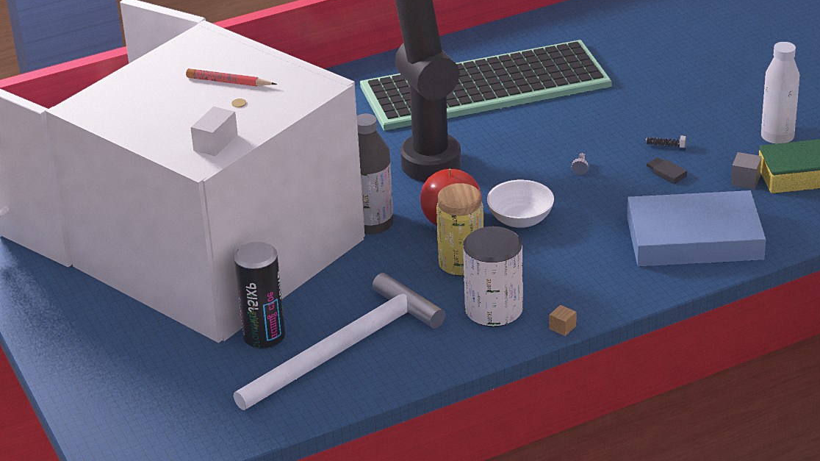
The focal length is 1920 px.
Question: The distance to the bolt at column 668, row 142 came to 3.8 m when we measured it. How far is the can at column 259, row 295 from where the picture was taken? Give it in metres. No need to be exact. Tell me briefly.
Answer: 3.3 m.

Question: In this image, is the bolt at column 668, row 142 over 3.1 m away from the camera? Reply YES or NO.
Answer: YES

